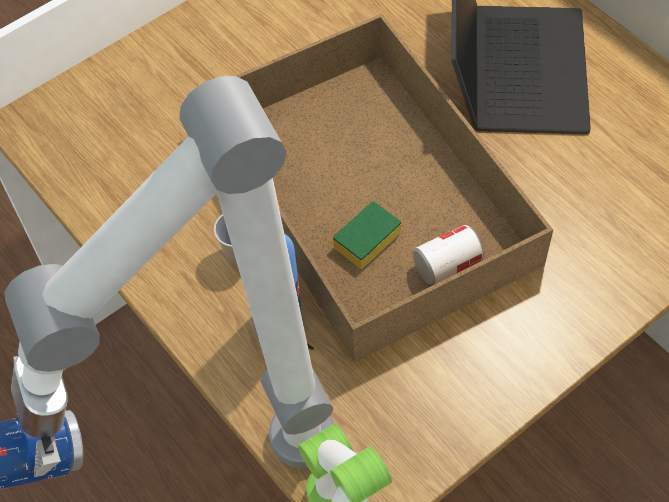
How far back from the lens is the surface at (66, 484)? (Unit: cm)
280
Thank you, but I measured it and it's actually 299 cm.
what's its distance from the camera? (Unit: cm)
299
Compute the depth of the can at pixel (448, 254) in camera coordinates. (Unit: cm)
209
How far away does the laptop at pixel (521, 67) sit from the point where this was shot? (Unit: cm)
242
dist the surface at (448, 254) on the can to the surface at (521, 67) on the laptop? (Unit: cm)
56
